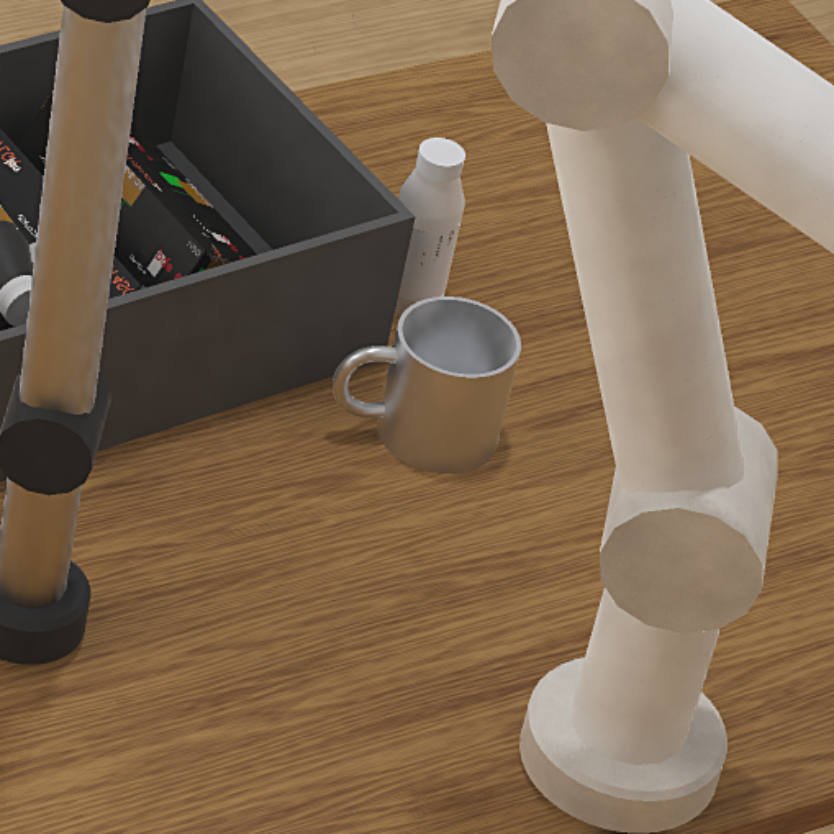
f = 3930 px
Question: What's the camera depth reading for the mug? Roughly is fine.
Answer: 8 ft

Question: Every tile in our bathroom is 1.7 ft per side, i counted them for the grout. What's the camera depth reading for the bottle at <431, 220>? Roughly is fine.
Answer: 8 ft

